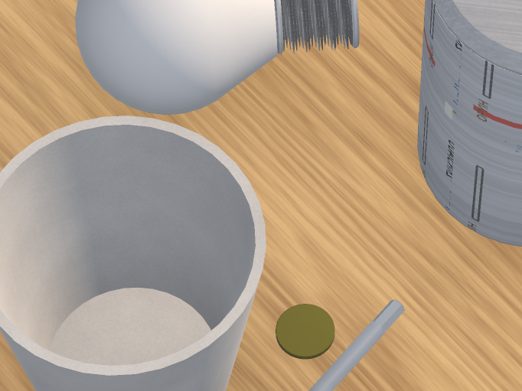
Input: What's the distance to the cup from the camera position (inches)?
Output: 36.7in
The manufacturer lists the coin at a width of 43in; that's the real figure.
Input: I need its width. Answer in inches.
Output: 43in can't be right. It looks like about 0.7in.
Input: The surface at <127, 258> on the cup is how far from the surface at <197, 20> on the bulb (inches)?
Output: 3in
